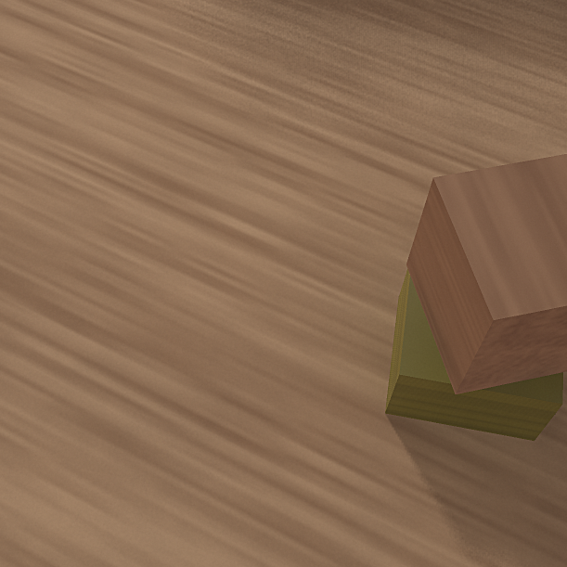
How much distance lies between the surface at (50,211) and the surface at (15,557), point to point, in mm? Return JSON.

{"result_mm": 101}

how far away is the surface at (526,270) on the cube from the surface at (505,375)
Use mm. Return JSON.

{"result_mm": 32}

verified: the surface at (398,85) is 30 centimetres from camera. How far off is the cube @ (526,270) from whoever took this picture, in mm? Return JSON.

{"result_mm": 193}

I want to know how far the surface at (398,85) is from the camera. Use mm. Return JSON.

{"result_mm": 300}

